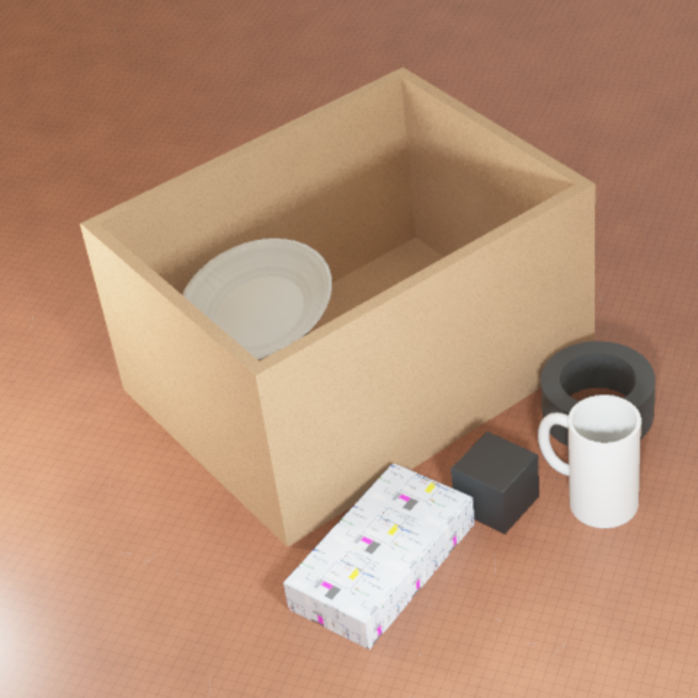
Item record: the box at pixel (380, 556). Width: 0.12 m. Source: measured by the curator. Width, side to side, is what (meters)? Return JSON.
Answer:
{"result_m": 0.12}
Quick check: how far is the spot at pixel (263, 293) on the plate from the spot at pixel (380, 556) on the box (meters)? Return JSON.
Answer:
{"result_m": 0.4}
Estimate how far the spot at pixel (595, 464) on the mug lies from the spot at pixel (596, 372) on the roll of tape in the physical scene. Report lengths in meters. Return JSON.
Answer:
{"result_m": 0.25}
